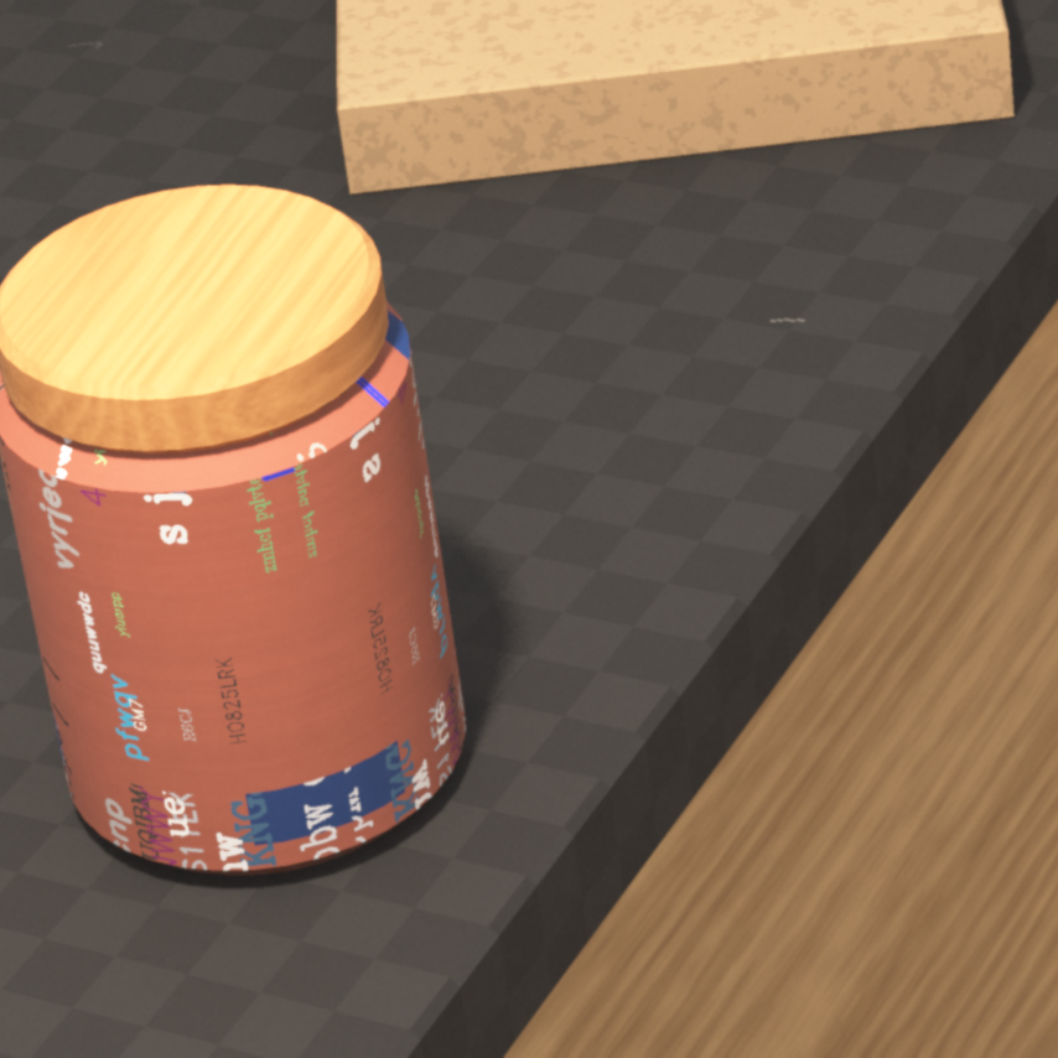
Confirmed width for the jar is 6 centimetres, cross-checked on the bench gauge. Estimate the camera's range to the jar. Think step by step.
Actual span = 6.0 cm (from the question)
Edges: (22, 565), (432, 496)
Apparent span = √((432 - 22)² + (565 - 496)²) = 416 px
Focal length ≈ 5040 px
Distance from the camera = focal length × actual span / apparent span = 5040 × 6.0 / 416 = 72.7 cm
